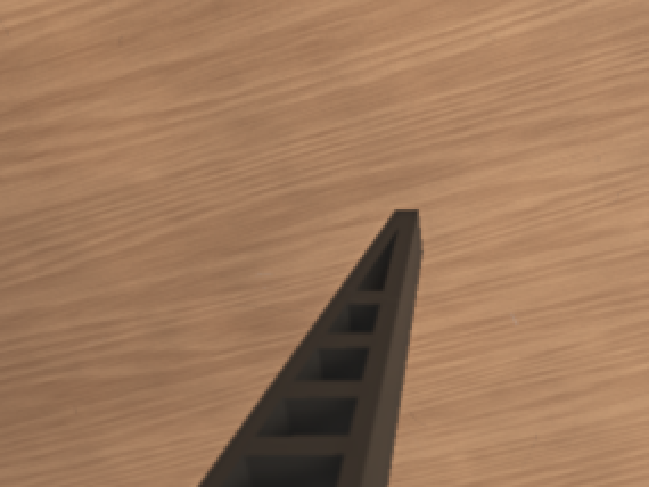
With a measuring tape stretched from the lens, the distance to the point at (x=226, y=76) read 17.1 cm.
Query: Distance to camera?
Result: 17.1 cm.
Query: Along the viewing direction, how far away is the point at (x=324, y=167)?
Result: 18 cm.
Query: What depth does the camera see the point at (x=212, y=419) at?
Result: 23.8 cm.
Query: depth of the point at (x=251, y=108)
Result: 17.5 cm.
